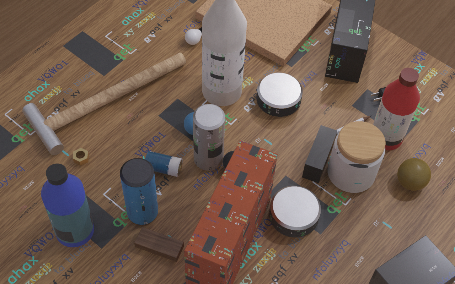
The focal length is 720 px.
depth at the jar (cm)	117.4
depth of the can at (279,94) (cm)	133.3
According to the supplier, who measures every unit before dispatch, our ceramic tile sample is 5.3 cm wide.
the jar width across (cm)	8.3
